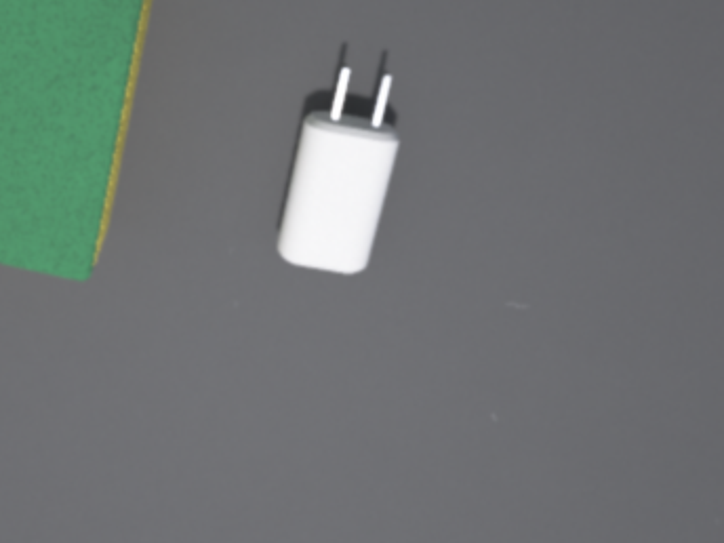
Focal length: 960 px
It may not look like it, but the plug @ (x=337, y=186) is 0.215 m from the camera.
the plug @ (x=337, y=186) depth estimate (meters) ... 0.215
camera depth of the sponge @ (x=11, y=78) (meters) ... 0.182
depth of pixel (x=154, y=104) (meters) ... 0.215
